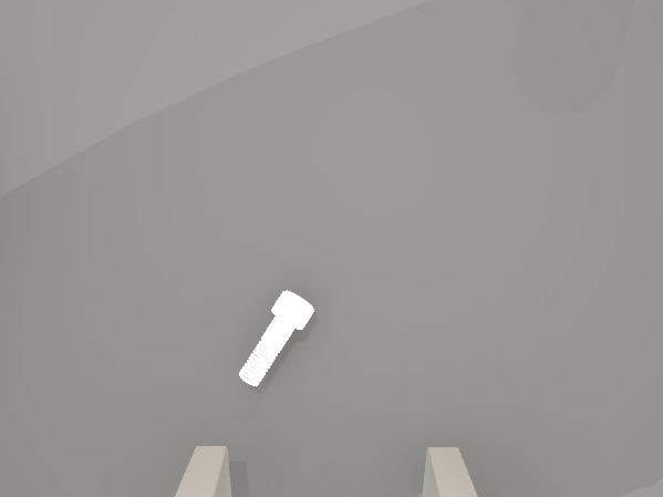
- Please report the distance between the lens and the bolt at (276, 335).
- 12.2 centimetres.
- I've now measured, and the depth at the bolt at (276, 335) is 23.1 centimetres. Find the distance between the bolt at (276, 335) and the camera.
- 23.1 centimetres.
